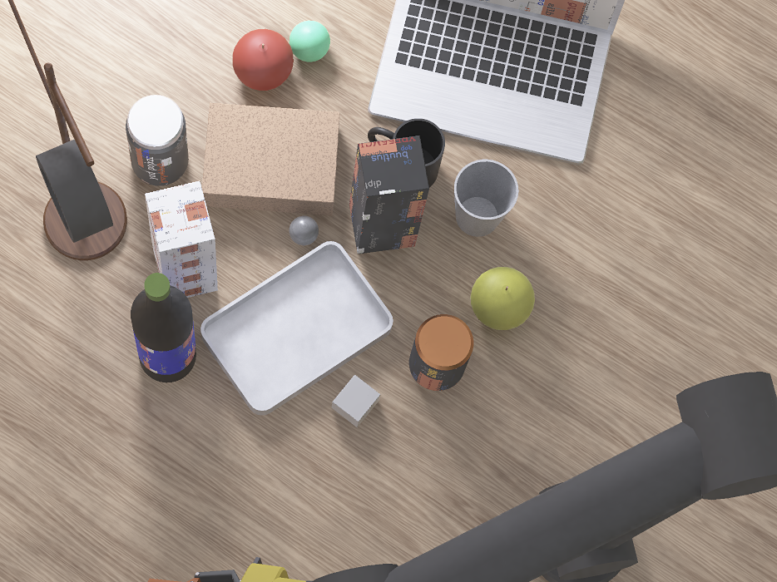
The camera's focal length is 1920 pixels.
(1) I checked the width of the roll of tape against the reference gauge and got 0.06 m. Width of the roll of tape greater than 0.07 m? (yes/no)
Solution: No
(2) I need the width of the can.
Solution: 0.08 m
